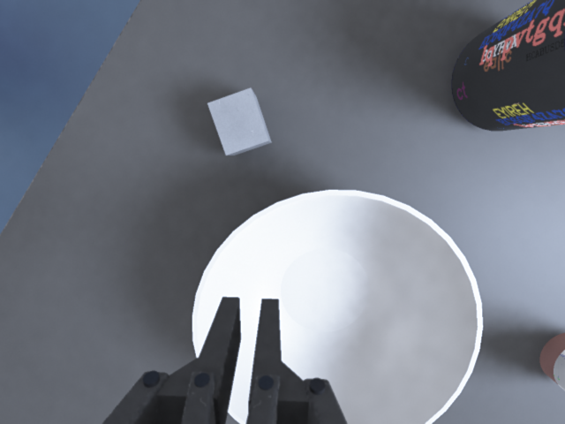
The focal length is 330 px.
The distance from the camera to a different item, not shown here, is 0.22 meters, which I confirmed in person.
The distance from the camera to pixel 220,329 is 0.12 meters.
